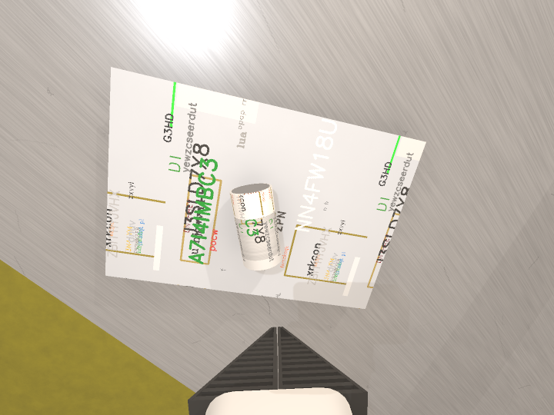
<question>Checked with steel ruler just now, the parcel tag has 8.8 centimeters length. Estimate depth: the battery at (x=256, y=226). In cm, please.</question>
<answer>Roughly 14.6 cm.</answer>
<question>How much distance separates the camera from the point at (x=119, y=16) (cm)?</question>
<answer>The depth is 14.8 cm.</answer>
